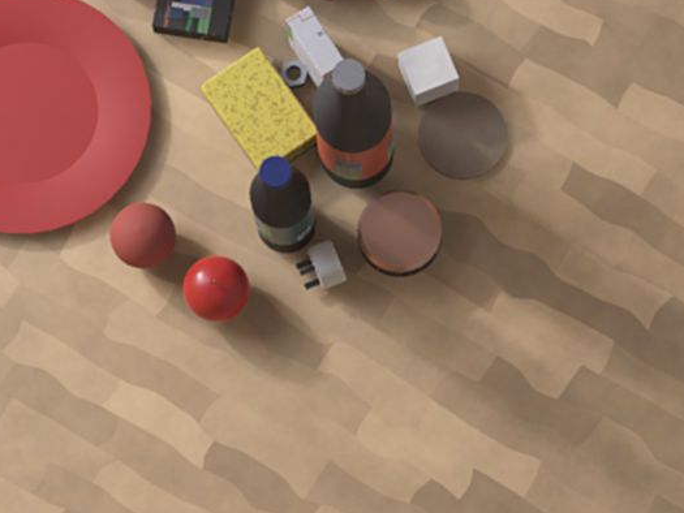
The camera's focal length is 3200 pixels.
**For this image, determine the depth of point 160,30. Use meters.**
3.29 meters from the camera.

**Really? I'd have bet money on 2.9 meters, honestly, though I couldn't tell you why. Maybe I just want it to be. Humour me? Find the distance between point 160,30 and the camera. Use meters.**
Close to 3.29 meters.

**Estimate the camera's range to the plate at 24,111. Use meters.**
I'd say 3.28 meters.

